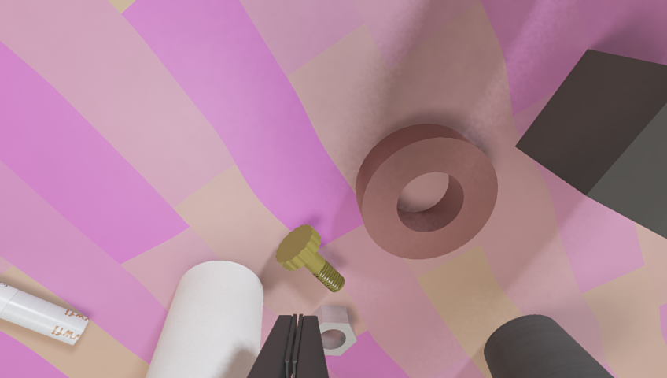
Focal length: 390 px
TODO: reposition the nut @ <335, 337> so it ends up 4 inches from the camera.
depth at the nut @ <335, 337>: 9 inches
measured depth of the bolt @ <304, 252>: 7 inches
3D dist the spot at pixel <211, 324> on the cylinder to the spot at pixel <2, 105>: 5 inches
